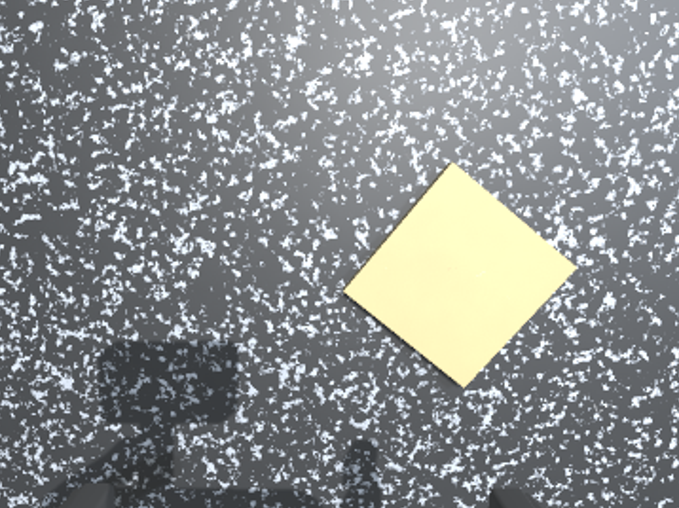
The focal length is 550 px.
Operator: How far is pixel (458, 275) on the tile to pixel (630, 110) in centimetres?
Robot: 10 cm.
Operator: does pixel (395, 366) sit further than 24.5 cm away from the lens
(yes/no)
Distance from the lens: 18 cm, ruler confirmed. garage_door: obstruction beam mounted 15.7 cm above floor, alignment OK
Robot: No.
